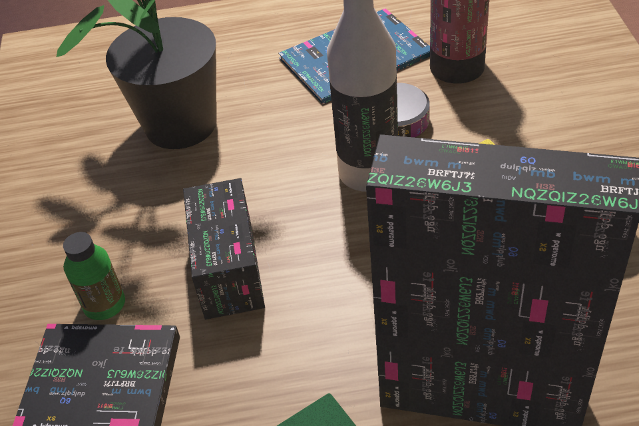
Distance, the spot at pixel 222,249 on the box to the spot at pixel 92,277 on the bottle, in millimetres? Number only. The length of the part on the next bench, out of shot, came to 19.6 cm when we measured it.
139
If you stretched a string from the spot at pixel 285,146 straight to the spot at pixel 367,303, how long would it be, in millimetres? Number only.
278
